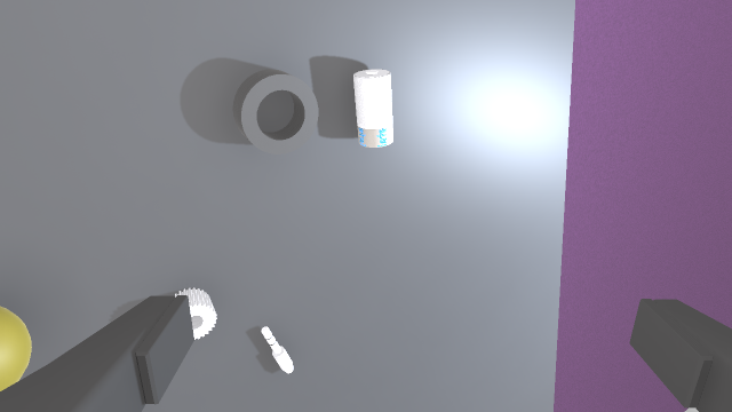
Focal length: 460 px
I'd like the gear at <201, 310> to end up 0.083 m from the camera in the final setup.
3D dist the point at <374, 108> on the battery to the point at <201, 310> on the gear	0.183 m.
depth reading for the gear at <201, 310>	0.314 m.
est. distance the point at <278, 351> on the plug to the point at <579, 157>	1.931 m.
